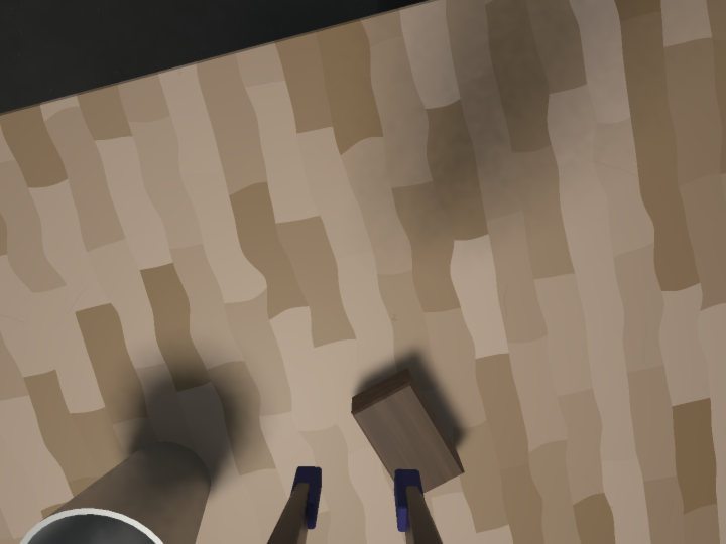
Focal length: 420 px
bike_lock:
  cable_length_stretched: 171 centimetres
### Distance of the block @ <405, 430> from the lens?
about 25 centimetres

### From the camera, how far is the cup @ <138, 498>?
about 21 centimetres

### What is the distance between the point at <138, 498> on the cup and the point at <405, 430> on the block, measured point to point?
about 14 centimetres

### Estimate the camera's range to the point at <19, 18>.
about 88 centimetres

